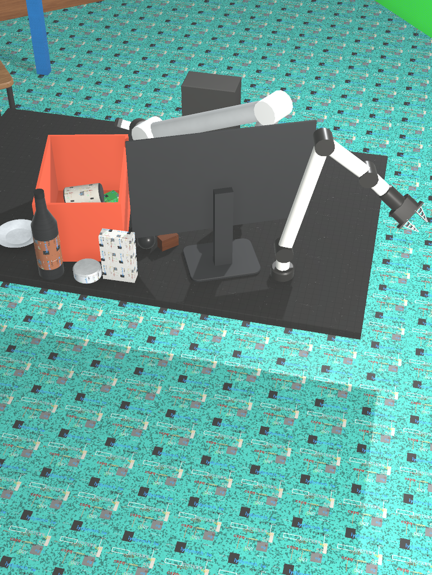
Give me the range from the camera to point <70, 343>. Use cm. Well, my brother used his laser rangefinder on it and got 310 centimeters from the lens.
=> 310
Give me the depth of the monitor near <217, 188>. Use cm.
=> 223
